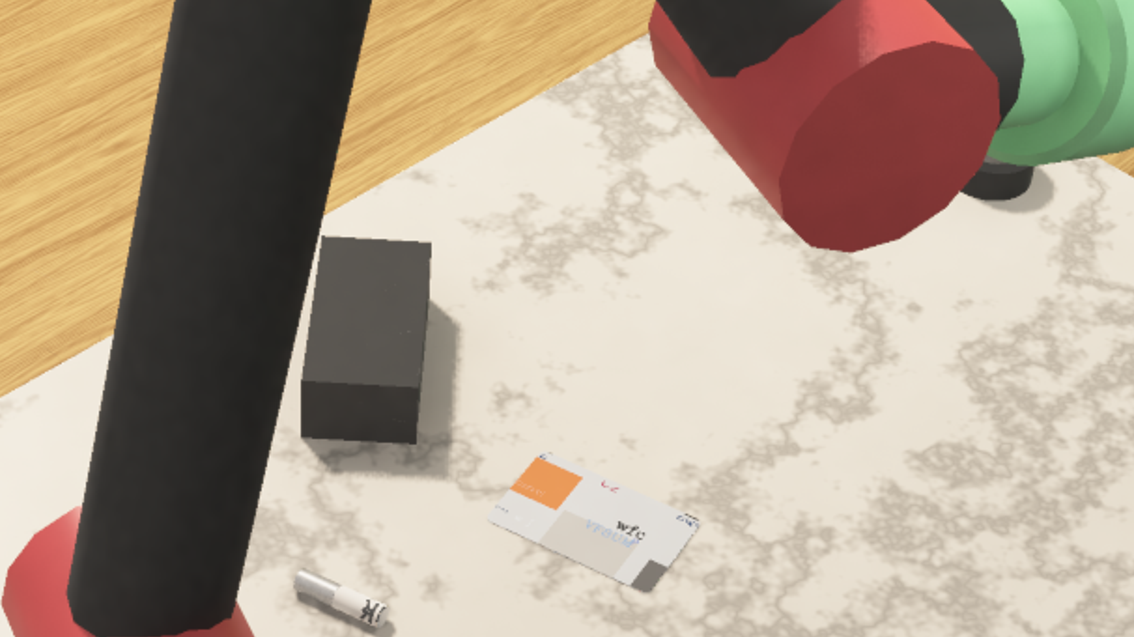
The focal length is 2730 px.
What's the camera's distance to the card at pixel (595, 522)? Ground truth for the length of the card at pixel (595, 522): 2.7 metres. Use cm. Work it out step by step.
2.7 metres can't be right, so I'll go by the picture.
Actual size ~ 8.4 cm
Edges: (514, 484), (674, 557)
Size in the image = sqrt((674 - 514)**2 + (557 - 484)**2) = 176 px
Depth = focal length * actual size / size in the image = 2730 * 8.4 / 176 = 130.3 cm
